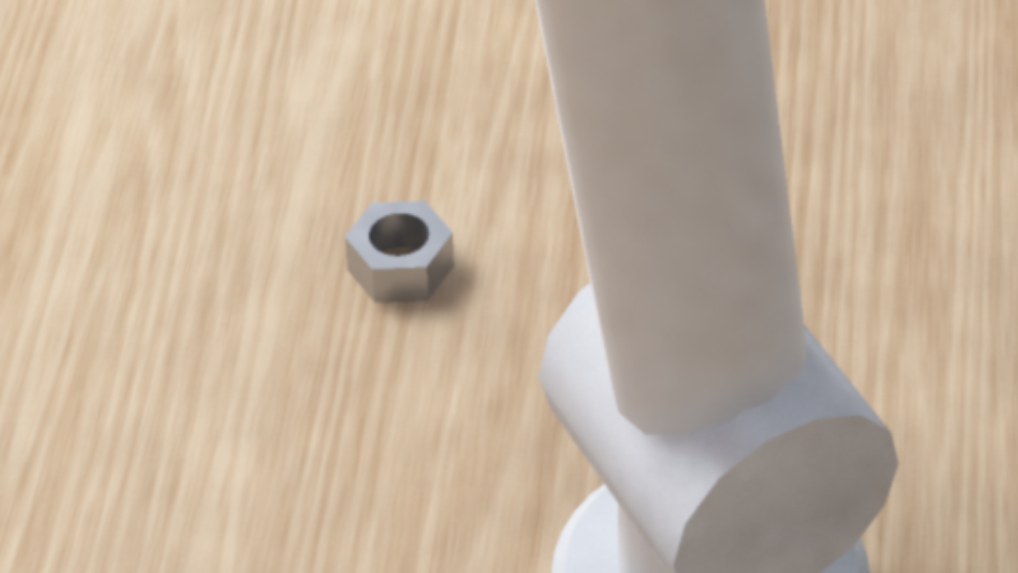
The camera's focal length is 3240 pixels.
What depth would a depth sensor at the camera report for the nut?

~113.4 cm

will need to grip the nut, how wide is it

~3.6 cm

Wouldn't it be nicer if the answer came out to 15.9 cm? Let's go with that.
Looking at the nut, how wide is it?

~3.6 cm

